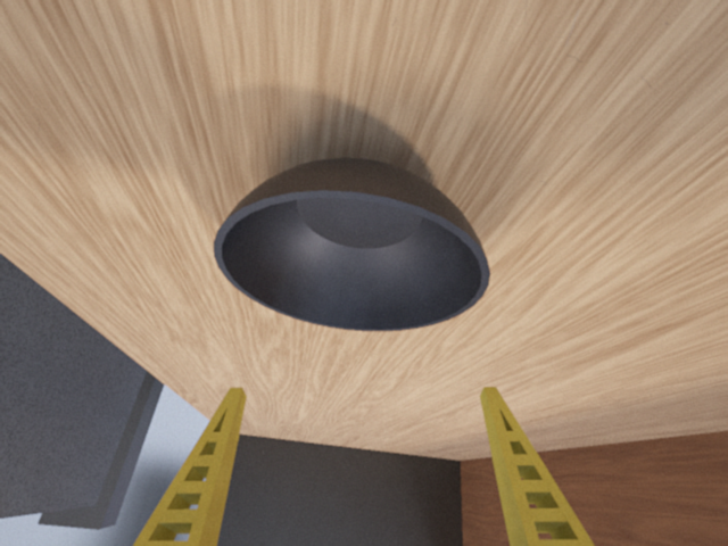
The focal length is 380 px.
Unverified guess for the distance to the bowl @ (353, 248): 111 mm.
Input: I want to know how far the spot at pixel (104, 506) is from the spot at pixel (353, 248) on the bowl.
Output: 2096 mm.
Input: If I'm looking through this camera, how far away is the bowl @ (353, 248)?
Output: 195 mm.
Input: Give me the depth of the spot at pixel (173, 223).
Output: 198 mm.
